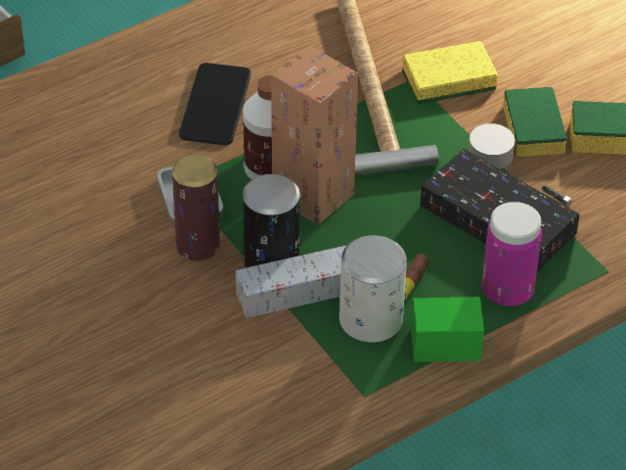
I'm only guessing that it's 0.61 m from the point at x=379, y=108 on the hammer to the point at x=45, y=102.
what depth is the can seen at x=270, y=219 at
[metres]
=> It's roughly 2.34 m from the lens.
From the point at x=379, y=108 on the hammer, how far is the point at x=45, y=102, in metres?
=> Close to 0.43 m.
